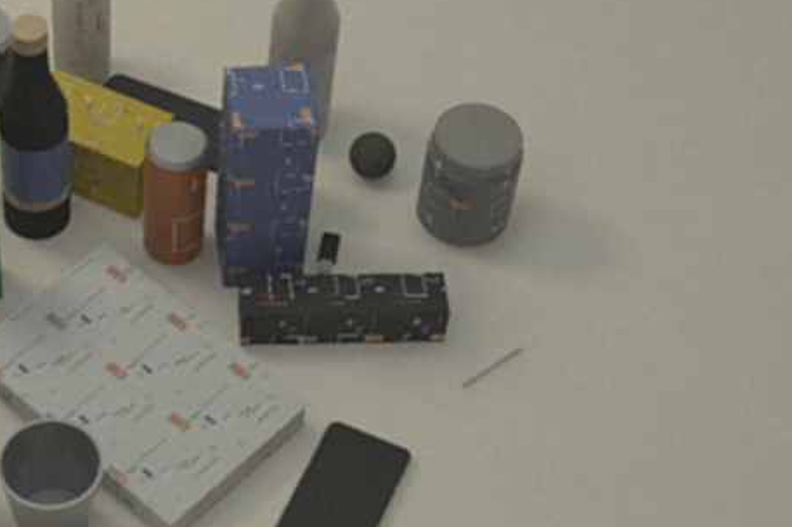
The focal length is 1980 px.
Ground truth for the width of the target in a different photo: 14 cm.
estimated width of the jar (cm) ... 8
